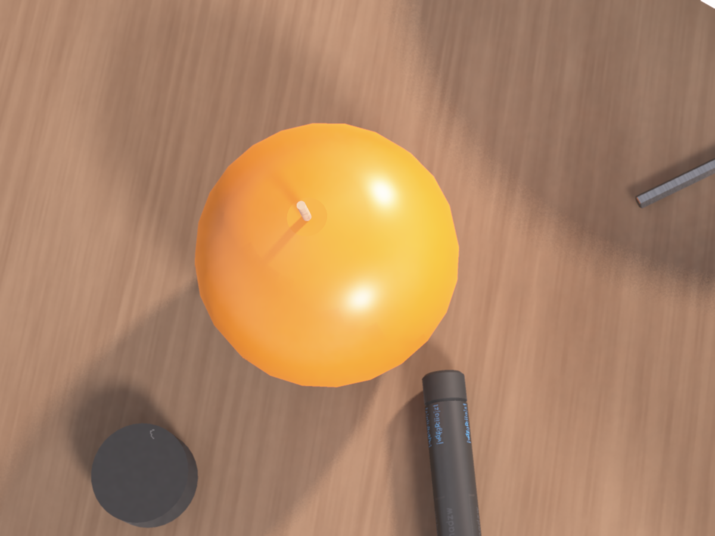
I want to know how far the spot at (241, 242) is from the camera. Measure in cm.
~42.9 cm
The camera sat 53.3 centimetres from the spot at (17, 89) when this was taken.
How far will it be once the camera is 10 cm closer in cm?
43.3 cm
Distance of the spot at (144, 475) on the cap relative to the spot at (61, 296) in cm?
~7.4 cm
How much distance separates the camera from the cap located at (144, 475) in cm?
~47.2 cm
